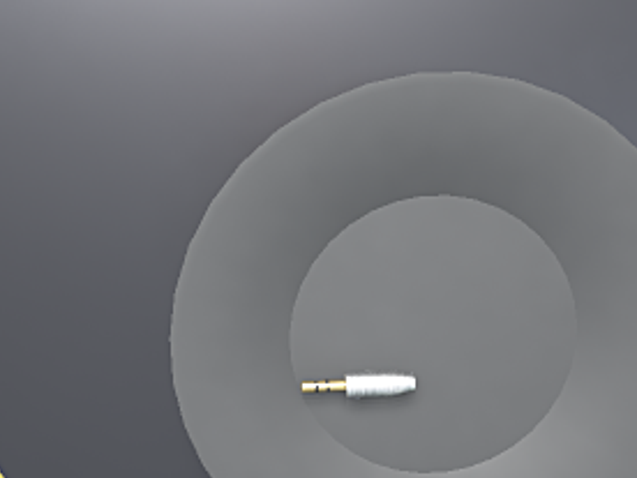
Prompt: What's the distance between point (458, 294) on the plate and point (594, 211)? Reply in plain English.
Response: Going straight from point (458, 294) on the plate to point (594, 211) covers 4.6 centimeters.

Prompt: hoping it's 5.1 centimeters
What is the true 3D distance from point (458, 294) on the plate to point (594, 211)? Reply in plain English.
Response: Straight-line distance, point (458, 294) on the plate to point (594, 211): 4.6 centimeters.

